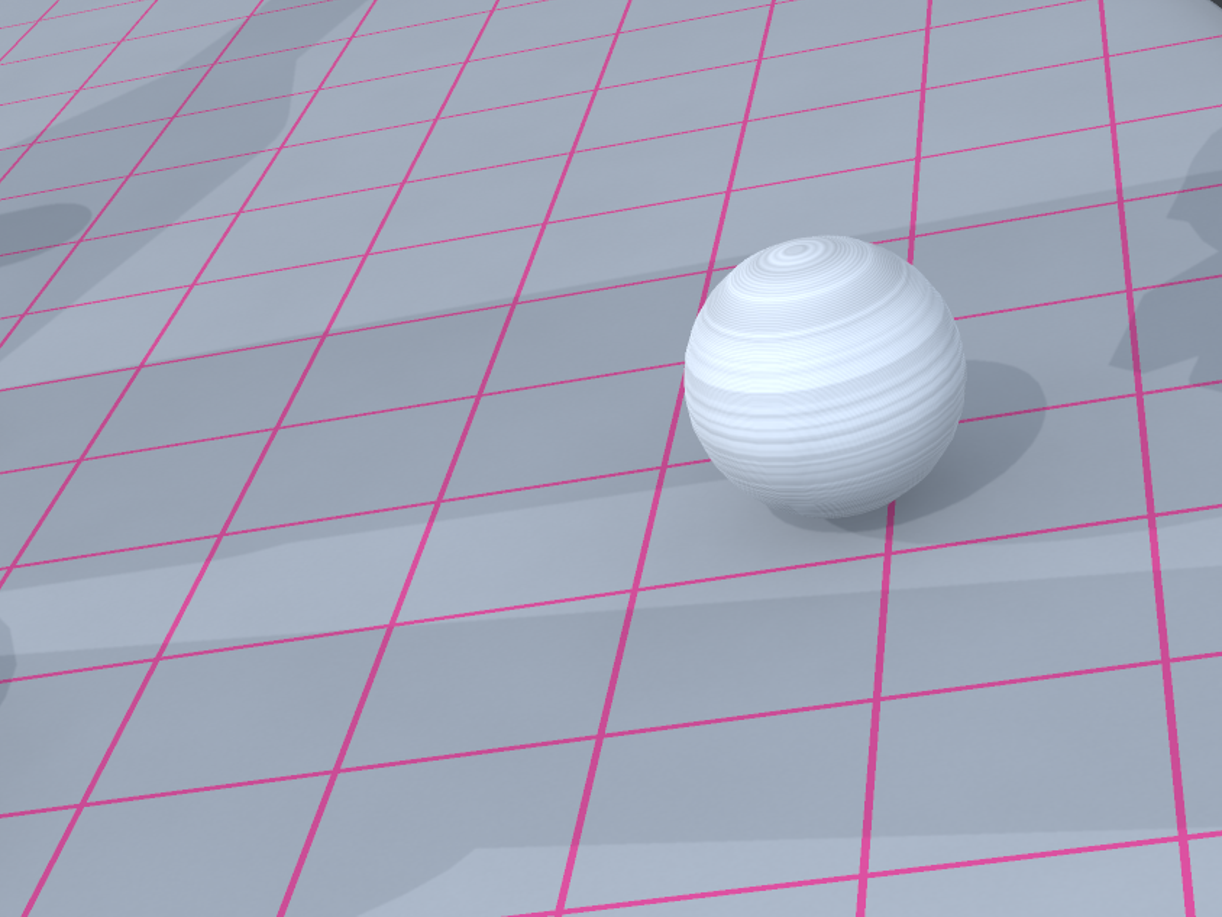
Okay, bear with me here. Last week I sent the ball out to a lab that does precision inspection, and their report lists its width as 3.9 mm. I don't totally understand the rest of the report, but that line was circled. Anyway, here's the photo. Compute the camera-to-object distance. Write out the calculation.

3.9 mm can't be right, so I'll go by the picture.
True size ≈ 3.9 cm
Endpoints: (726, 476), (925, 277)
Size in the image = √((925 − 726)² + (476 − 277)²) = 281 px
Focal length ≈ 2670 px
Depth = focal length × true size / size in the image = 2670 × 3.9 / 281 = 37.1 cm
